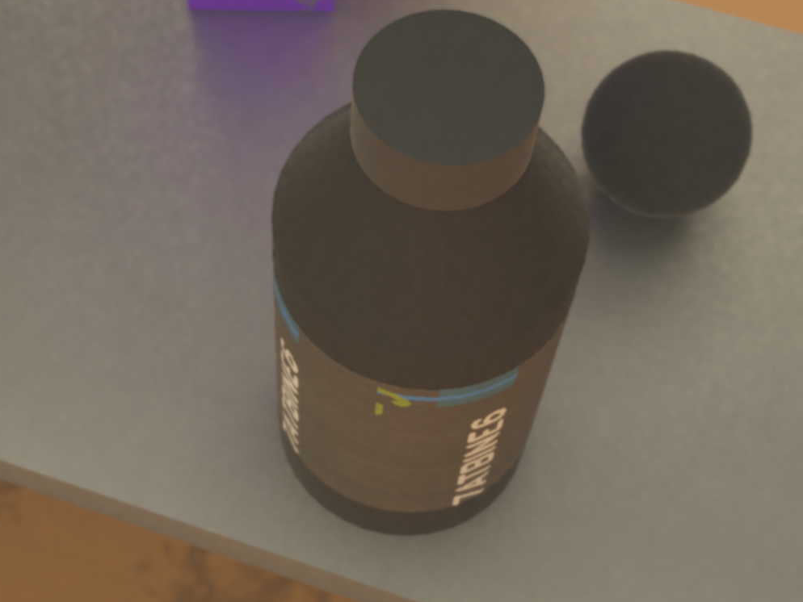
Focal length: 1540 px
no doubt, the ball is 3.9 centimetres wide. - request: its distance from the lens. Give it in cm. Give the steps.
True span ~ 3.9 cm (as stated)
Edge pixels: (606, 194), (726, 73)
Span in pixels = sqrt((726 - 606)**2 + (194 - 73)**2) = 170 px
Depth = focal length * true span / span in pixels = 1540 * 3.9 / 170 = 35.3 cm
